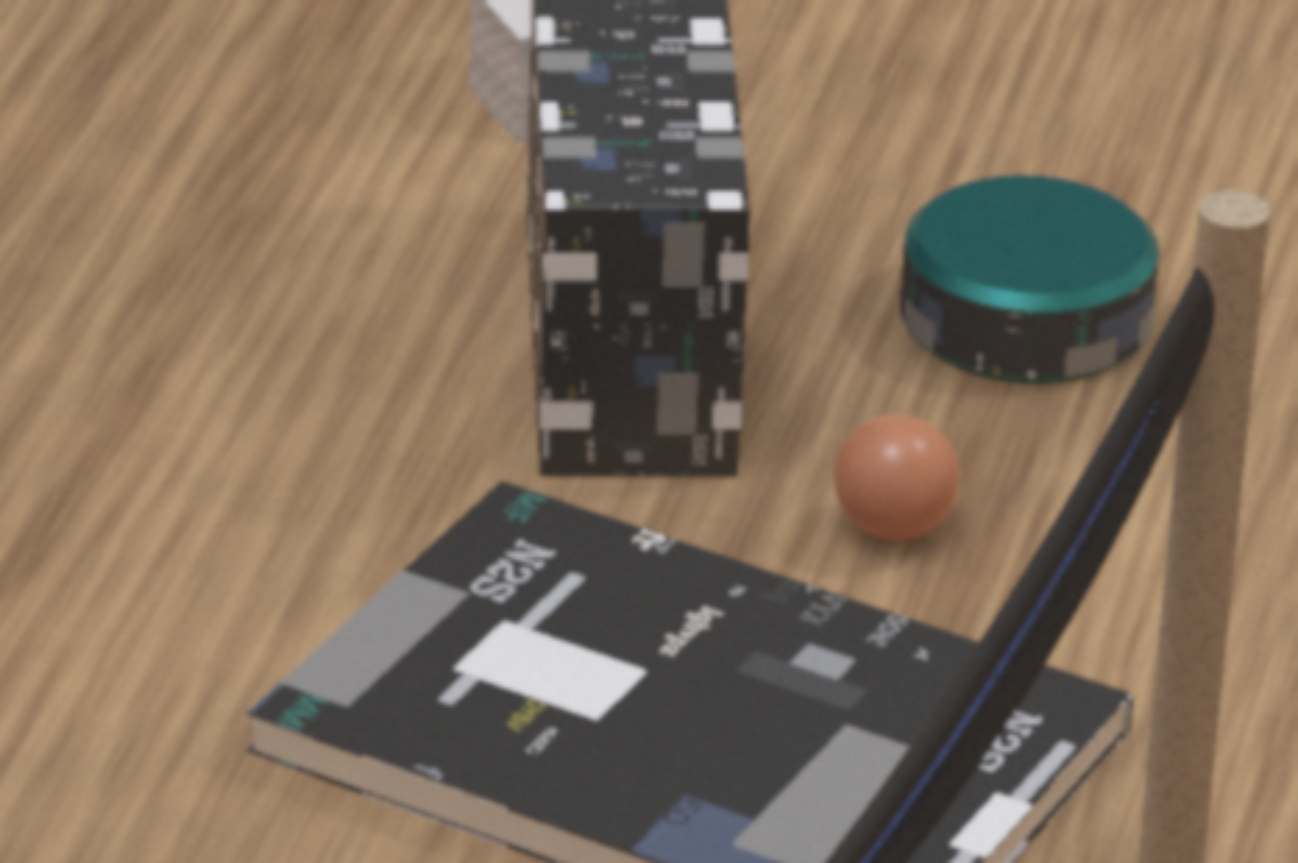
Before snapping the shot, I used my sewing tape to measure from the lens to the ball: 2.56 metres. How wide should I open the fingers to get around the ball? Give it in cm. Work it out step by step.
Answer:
Distance from the camera = 256.0 cm (given)
Endpoints: (834, 477), (956, 477)
Apparent size = 956 - 834 = 122 px
Focal length ≈ 6400 px
Physical size = distance from the camera · apparent size / focal length = 256.0 · 122 / 6400 = 4.9 cm
